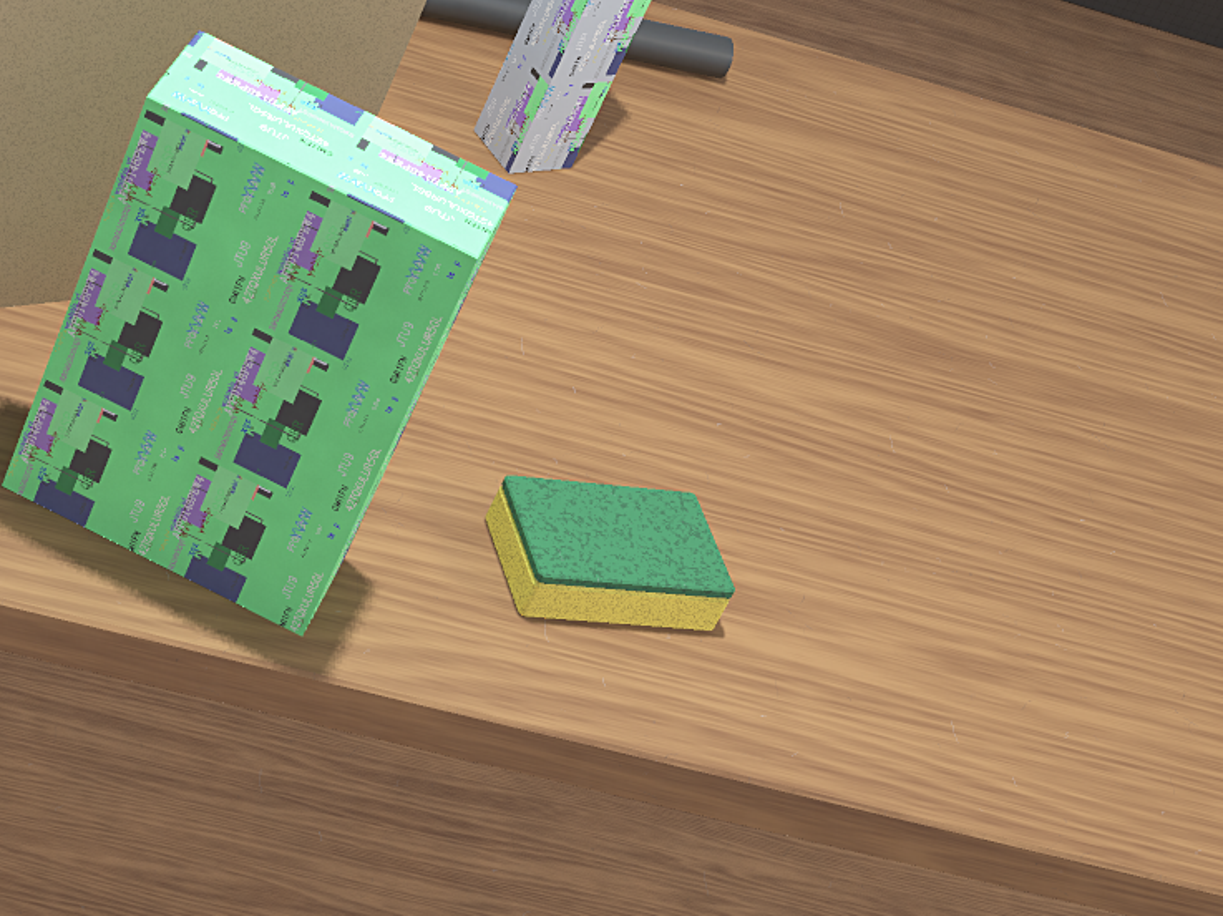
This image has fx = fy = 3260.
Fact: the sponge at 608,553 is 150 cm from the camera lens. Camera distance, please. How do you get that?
Depth = 150.0 cm (given)
There's nothing to calculate: the depth is 150.0 cm.
